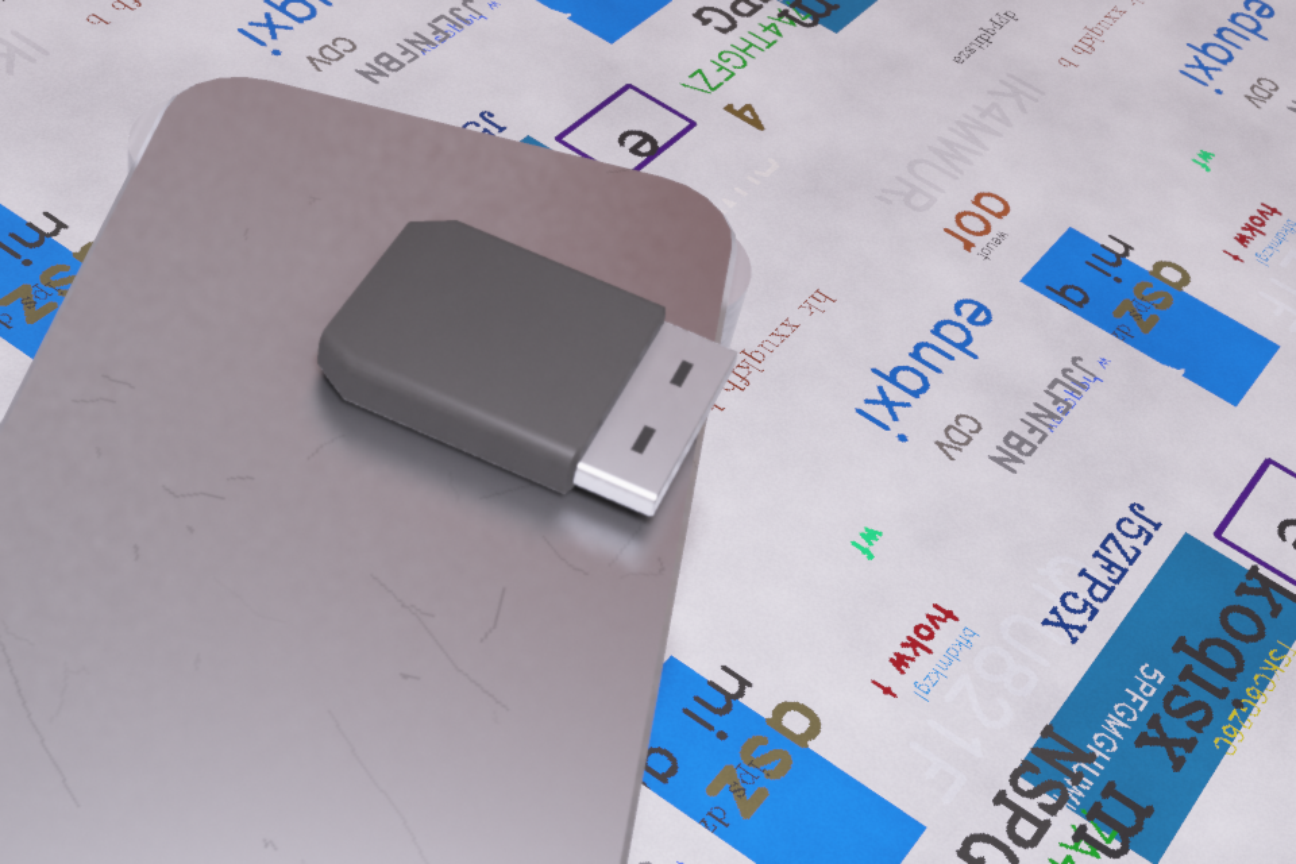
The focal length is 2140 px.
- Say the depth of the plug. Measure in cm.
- 29.9cm
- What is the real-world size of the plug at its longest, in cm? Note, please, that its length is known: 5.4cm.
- 5.4cm
